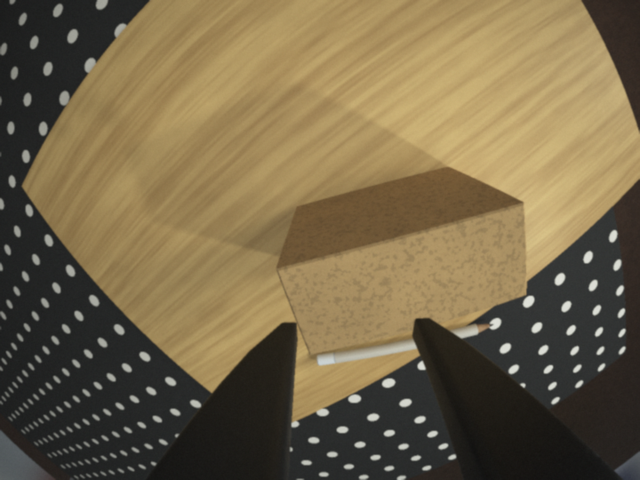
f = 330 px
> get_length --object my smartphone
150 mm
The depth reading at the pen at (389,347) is 230 mm.
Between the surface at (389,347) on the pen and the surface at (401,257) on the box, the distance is 137 mm.
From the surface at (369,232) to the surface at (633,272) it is 1886 mm.
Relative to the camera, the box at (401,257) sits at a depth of 116 mm.
